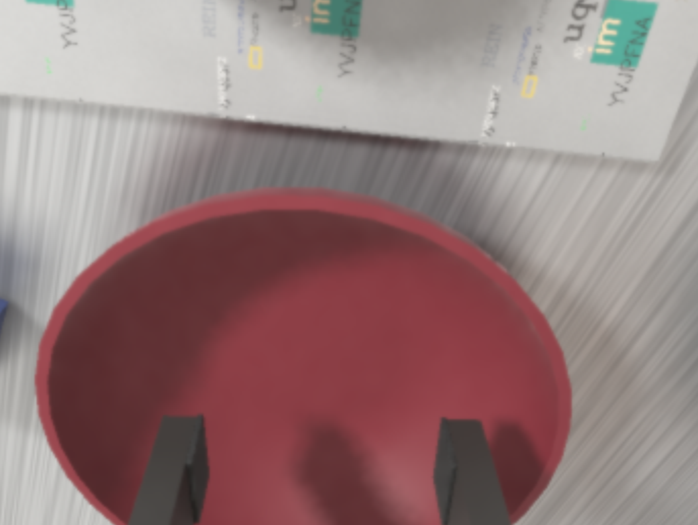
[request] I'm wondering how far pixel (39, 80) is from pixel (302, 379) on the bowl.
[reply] 0.105 m
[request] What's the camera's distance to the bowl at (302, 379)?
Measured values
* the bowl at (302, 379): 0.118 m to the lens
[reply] 0.118 m
